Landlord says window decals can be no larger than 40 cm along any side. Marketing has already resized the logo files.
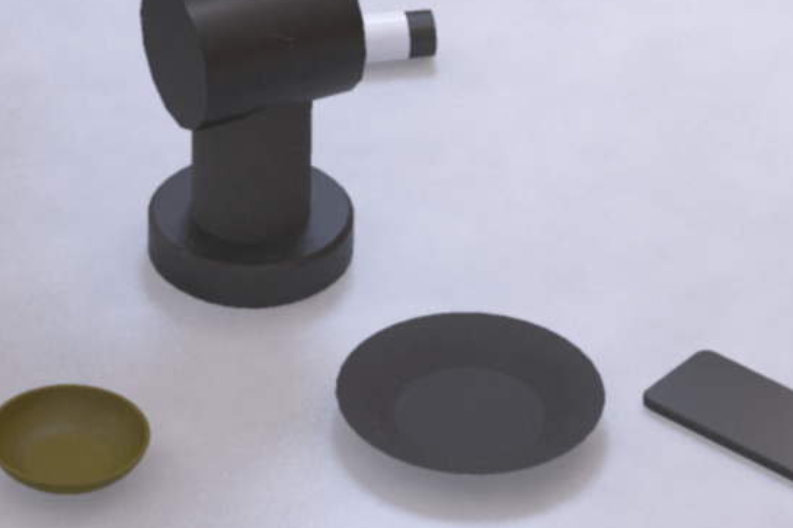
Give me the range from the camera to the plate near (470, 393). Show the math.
True size ≈ 16.9 cm
Edges: (336, 392), (604, 392)
Size in the image = 604 − 336 = 268 px
Focal length ≈ 5610 px
Depth = focal length × true size / size in the image = 5610 × 16.9 / 268 = 353.8 cm
